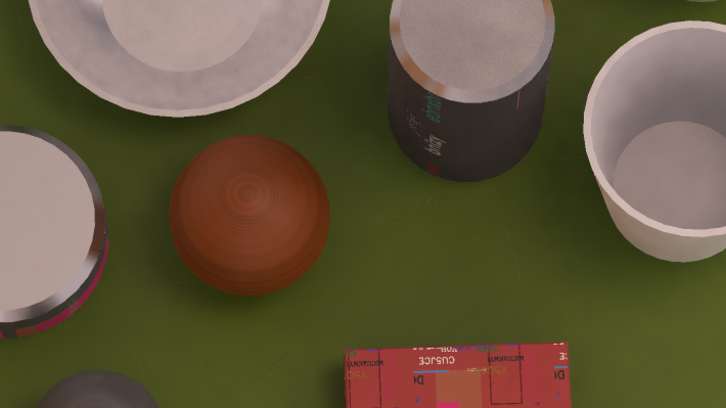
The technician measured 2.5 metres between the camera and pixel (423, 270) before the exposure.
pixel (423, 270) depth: 2.5 metres
